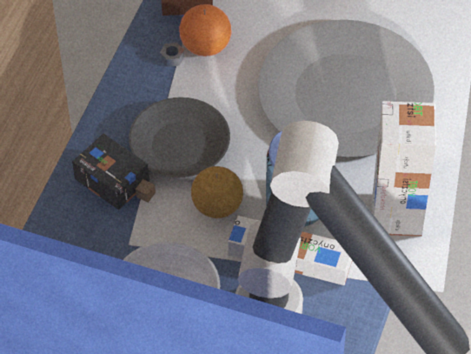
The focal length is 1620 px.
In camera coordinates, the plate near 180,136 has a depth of 237 cm.
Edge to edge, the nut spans 4 cm.
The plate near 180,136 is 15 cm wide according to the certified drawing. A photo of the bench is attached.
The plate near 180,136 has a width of 15 cm.
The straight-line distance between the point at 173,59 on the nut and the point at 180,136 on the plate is 14 cm.
